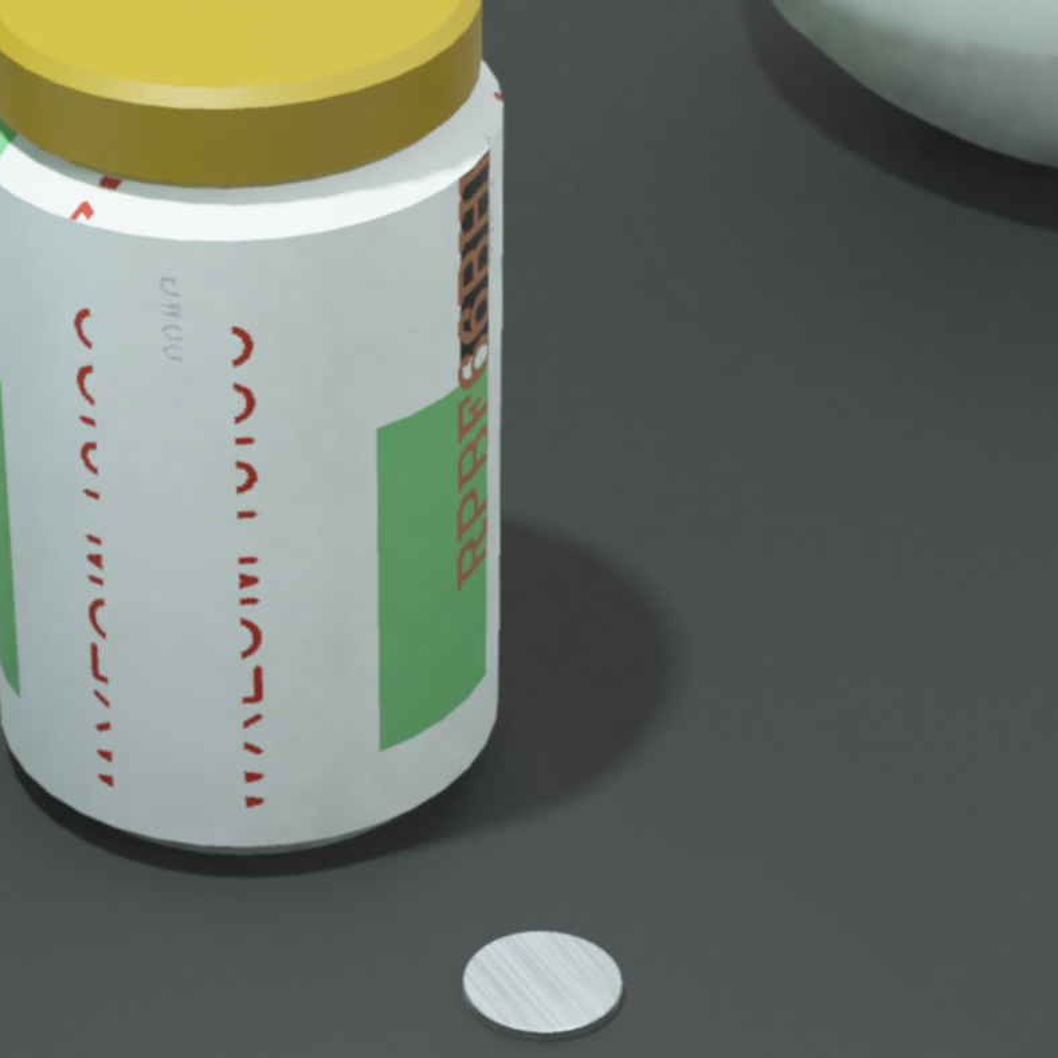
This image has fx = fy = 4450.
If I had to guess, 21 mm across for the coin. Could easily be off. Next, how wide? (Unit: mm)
22 mm.

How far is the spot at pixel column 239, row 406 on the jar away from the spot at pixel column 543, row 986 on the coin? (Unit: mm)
93 mm.

